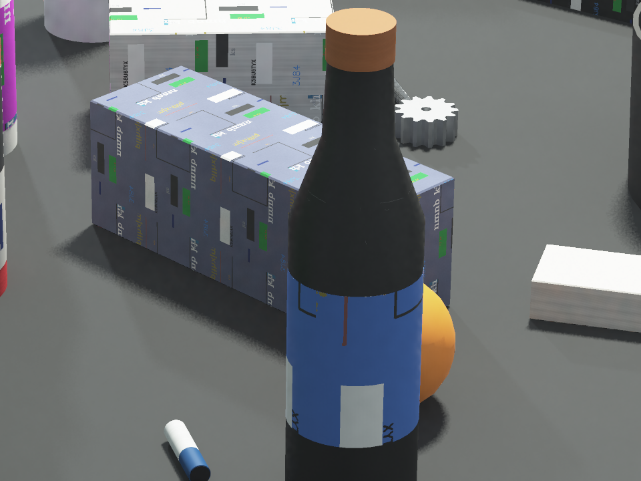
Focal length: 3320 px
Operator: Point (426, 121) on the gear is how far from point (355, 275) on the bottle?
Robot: That's roughly 0.42 m.
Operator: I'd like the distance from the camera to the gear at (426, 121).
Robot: 1.84 m or so.
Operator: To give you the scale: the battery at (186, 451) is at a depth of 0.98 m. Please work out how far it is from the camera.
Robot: 0.98 m.
